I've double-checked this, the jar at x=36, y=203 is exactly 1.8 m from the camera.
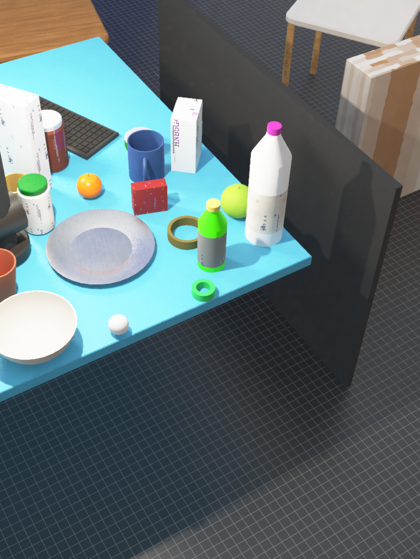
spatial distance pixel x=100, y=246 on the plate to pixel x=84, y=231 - 0.06 m
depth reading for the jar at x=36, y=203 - 1.8 m
